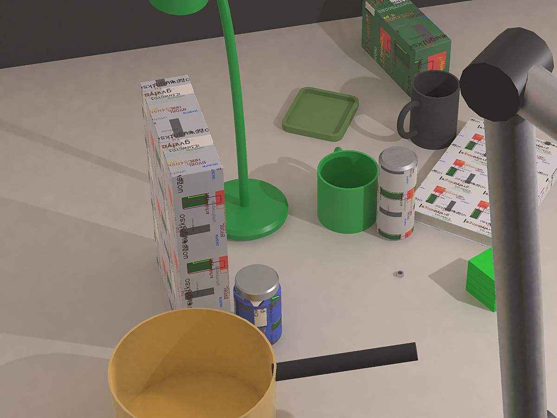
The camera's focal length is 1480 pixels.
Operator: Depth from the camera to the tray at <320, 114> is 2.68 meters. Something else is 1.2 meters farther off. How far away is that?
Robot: 3.88 meters
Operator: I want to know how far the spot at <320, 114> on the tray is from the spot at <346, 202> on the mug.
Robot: ~0.33 meters
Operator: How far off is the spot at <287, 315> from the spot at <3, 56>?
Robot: ~0.85 meters
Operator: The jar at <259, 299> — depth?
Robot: ~2.18 meters
